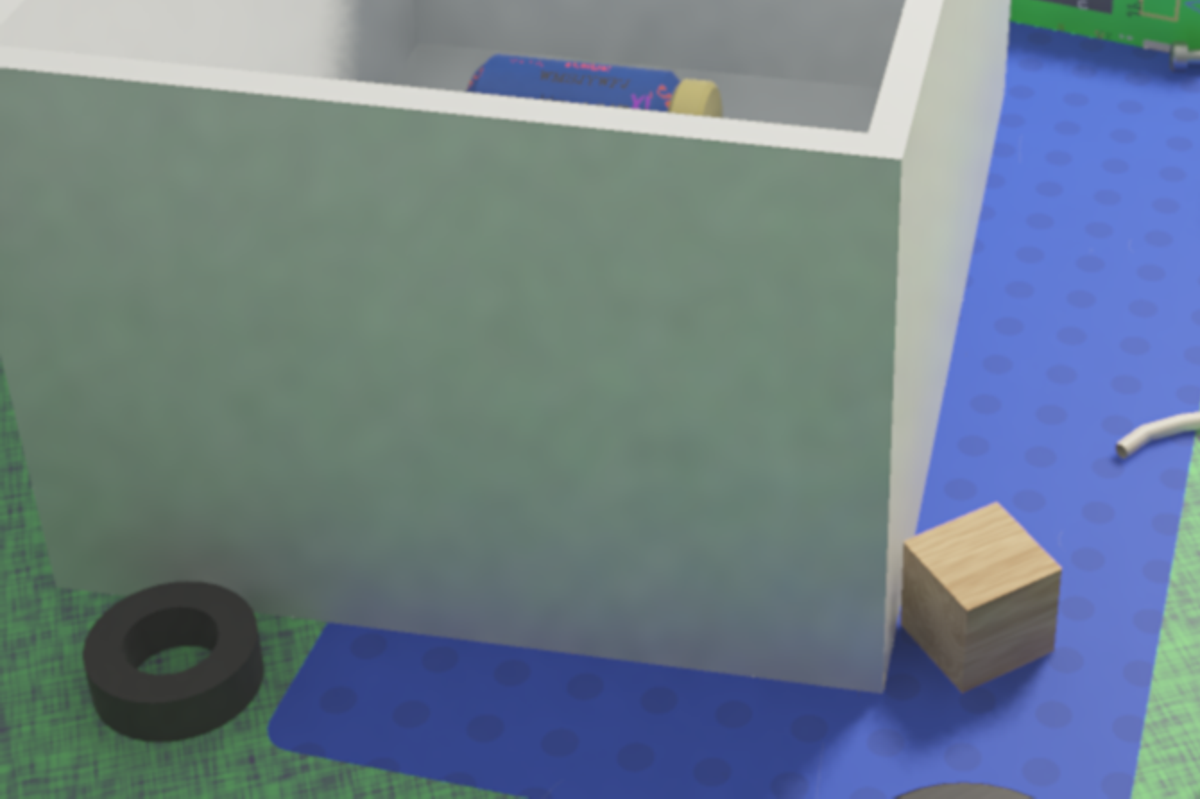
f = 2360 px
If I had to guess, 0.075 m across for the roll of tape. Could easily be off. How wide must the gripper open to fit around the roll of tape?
That'd be about 0.056 m.

